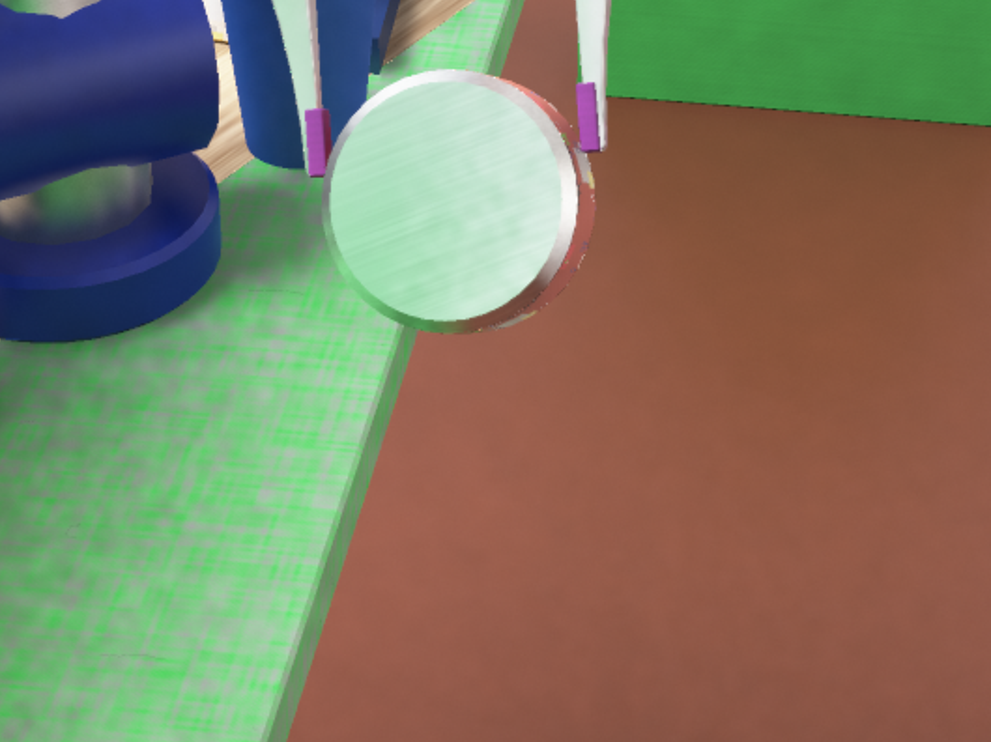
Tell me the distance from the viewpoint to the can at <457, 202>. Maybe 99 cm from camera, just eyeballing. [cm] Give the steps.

Real span ≈ 8.8 cm
Edges: (322, 201), (595, 201)
Apparent span = 595 - 322 = 273 px
Focal length ≈ 3460 px
Distance from the camera = focal length · real span / apparent span = 3460 · 8.8 / 273 = 111.5 cm
